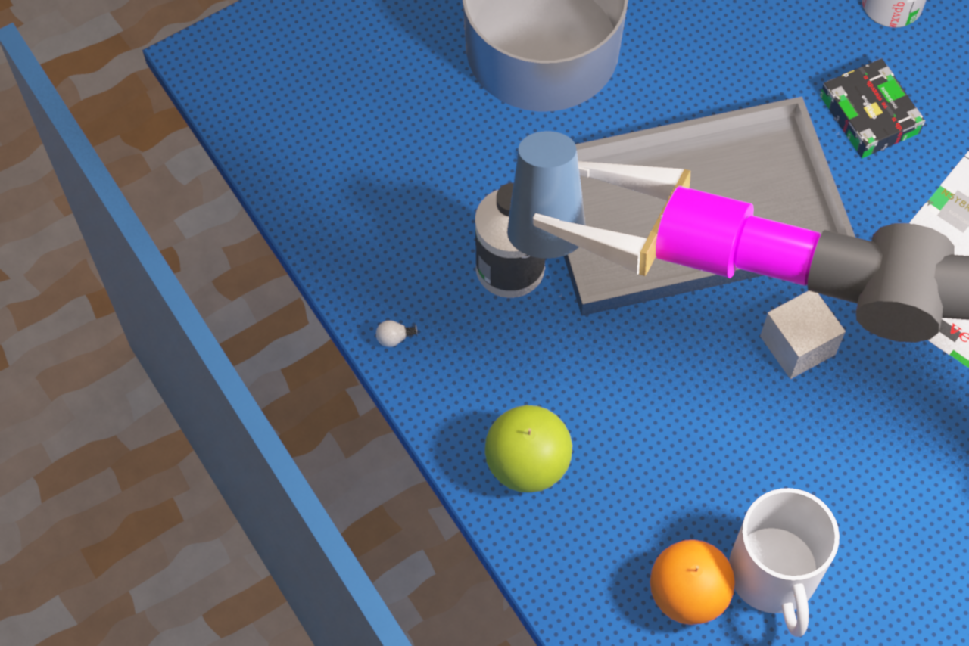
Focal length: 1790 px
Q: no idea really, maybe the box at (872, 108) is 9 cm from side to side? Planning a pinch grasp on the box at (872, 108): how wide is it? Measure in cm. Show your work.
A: Distance from the camera: about 185.8 cm
Edges: (841, 128), (902, 87)
Apparent span = sqrt((902 - 841)^2 + (128 - 87)^2) = 73 px
Actual span = distance from the camera * apparent span / focal length = 185.8 * 73 / 1790 = 7.6 cm
